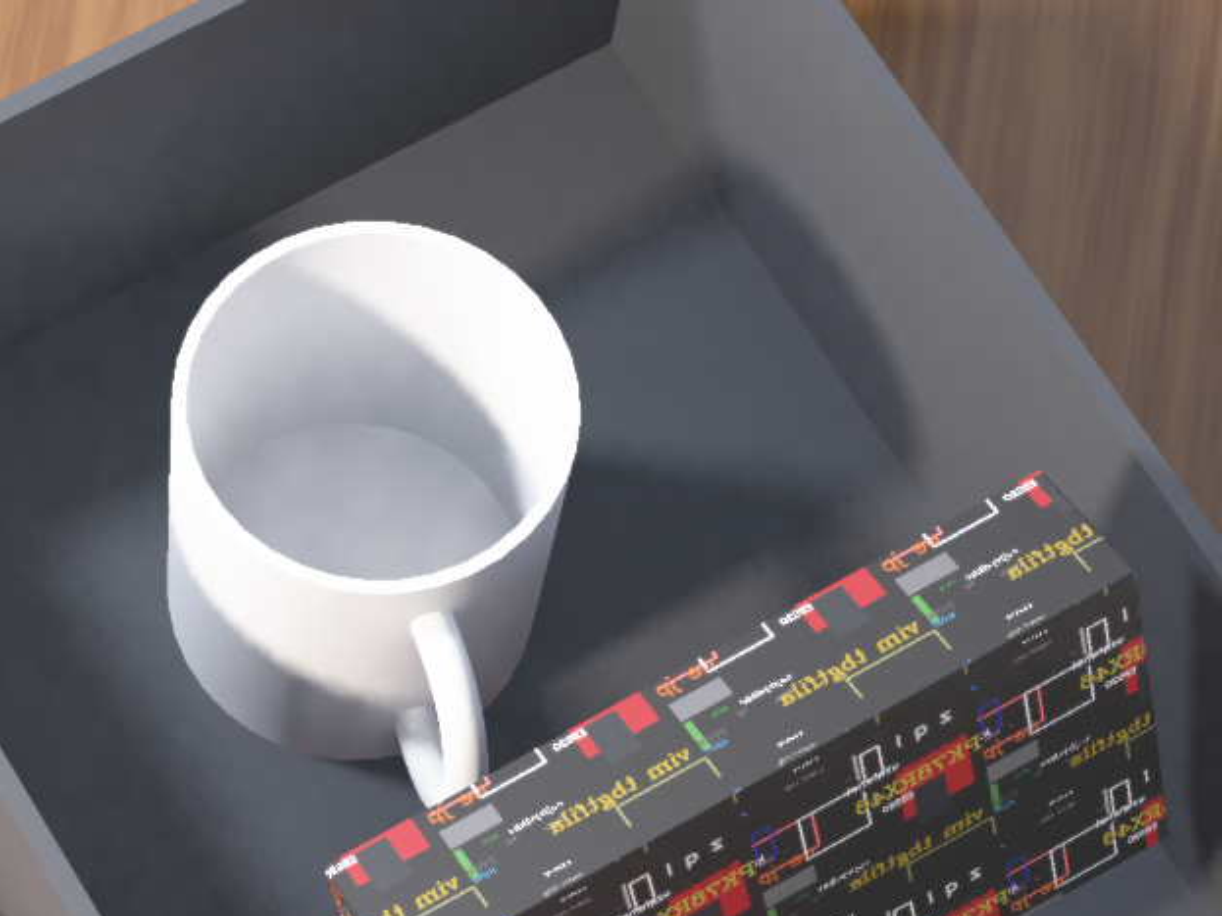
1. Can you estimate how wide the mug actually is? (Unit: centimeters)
~8.8 centimeters
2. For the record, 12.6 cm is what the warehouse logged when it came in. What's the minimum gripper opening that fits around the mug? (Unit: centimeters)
12.6 centimeters
